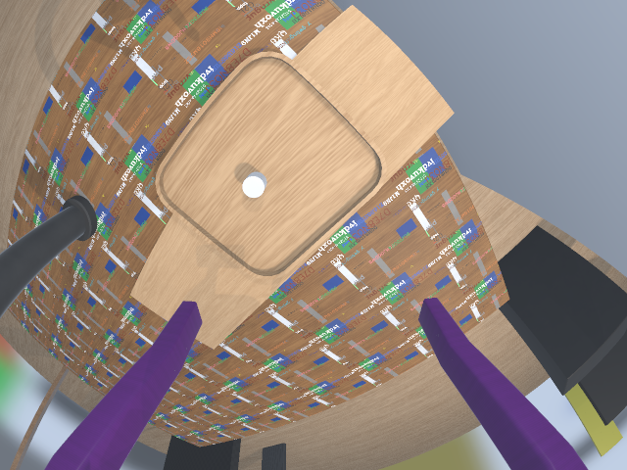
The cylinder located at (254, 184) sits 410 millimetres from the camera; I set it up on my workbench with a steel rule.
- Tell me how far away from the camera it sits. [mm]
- The z-distance from the camera to the cylinder located at (254, 184) is 410 millimetres.
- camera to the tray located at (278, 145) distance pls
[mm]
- The camera depth at the tray located at (278, 145) is 416 millimetres.
